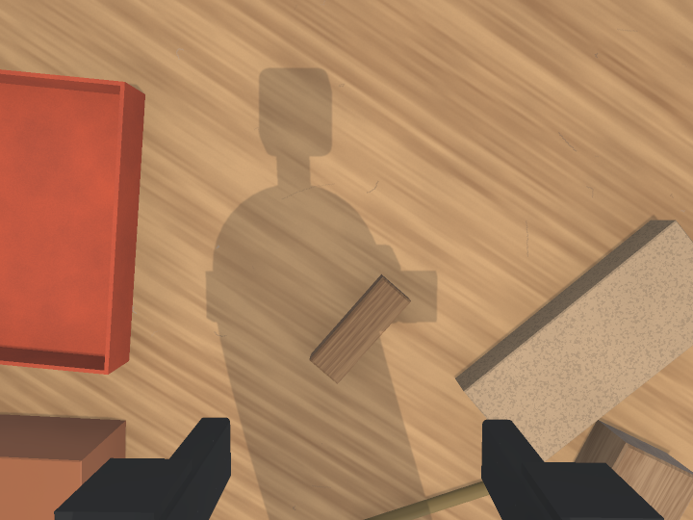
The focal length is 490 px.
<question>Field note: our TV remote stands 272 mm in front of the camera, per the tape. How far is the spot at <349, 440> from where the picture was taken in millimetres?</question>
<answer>303</answer>
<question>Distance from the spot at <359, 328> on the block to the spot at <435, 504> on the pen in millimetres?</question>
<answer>119</answer>
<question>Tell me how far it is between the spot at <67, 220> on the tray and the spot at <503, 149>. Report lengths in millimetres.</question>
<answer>259</answer>
